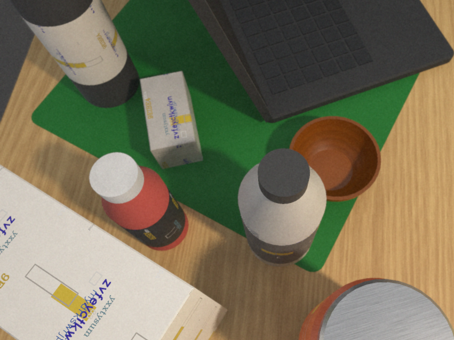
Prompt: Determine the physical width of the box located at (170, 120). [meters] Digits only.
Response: 0.042

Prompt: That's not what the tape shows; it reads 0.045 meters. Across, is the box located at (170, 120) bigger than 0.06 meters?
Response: No

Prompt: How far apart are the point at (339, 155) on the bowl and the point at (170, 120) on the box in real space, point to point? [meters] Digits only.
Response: 0.173

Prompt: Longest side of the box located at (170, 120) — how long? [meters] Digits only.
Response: 0.091

